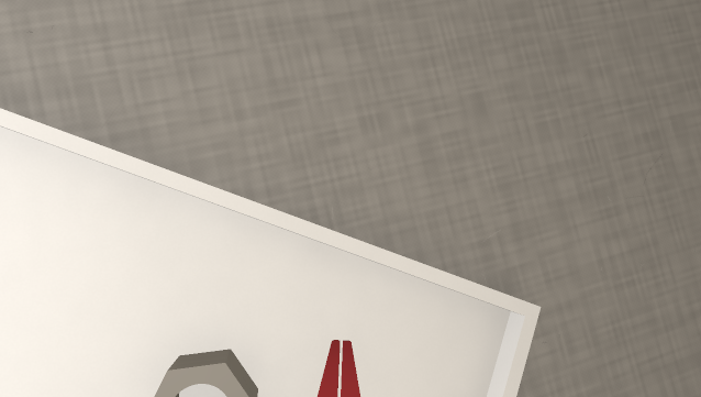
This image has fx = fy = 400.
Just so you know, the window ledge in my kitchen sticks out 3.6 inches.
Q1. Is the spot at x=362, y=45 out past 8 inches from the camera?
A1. No.

